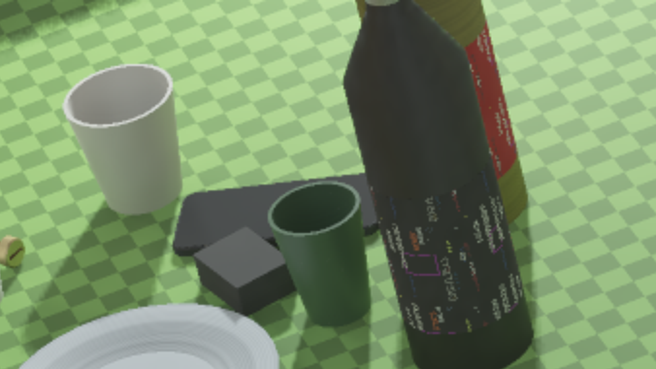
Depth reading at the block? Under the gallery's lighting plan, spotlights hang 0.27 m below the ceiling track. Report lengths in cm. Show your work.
Physical size ≈ 5.9 cm
Edges: (209, 291), (280, 253)
Size in the image = √((280 - 209)² + (291 - 253)²) = 81 px
Focal length ≈ 6090 px
Depth = focal length · physical size / size in the image = 6090 · 5.9 / 81 = 443.6 cm
